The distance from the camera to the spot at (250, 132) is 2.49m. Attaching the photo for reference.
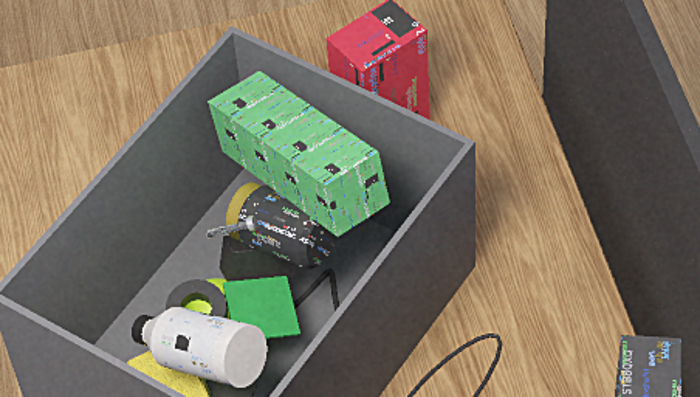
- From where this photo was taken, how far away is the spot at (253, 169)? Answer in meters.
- 2.55m
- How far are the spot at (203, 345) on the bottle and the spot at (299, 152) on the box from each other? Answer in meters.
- 0.26m
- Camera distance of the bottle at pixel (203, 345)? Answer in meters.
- 2.4m
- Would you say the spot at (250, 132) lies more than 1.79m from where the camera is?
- Yes
